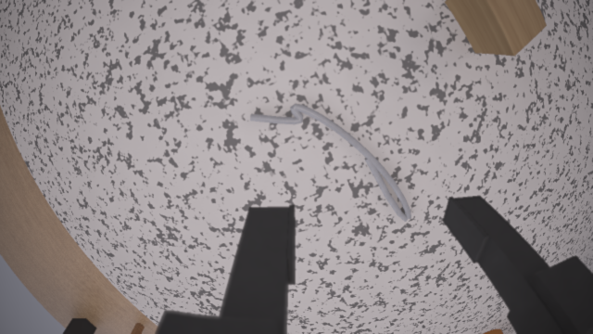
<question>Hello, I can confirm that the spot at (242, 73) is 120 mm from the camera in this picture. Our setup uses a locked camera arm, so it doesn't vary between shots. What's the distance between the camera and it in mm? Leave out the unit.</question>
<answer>120</answer>
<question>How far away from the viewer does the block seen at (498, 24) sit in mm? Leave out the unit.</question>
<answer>74</answer>
